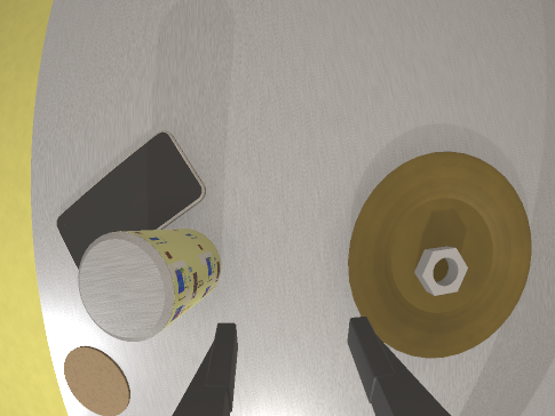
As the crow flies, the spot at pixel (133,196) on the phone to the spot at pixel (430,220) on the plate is 27.2 centimetres.
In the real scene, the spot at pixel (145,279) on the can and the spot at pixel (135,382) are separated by 20.1 centimetres, point to point.
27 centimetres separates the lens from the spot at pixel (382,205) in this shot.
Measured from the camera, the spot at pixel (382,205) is 27 centimetres away.
